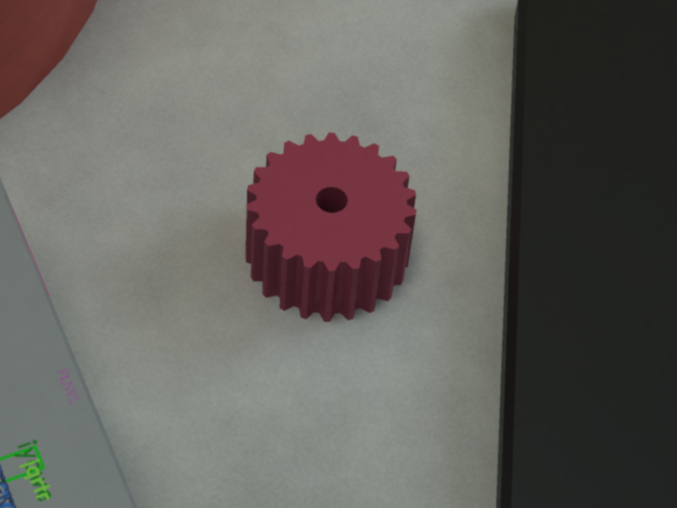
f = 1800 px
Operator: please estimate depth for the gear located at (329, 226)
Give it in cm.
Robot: about 39.1 cm
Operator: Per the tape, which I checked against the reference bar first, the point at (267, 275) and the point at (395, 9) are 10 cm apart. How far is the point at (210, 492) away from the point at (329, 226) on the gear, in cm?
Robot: about 6.7 cm
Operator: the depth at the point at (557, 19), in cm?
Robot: about 47 cm
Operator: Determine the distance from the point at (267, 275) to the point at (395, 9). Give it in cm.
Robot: 10 cm
